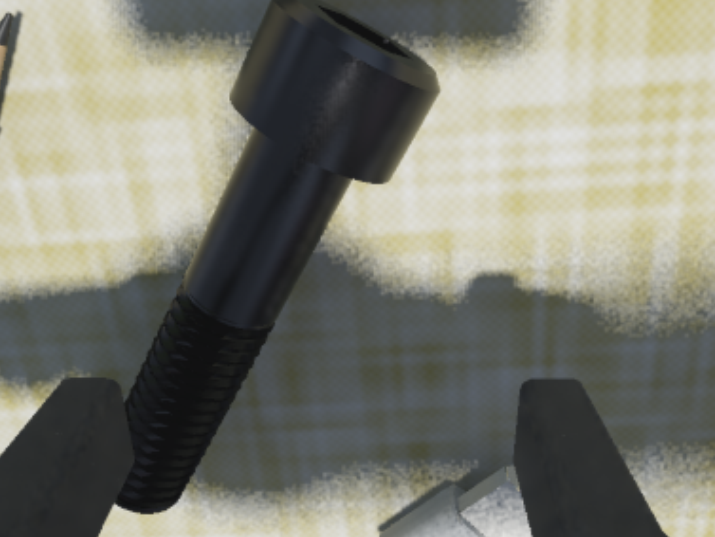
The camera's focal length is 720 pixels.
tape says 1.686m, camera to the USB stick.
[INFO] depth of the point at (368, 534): 0.181m
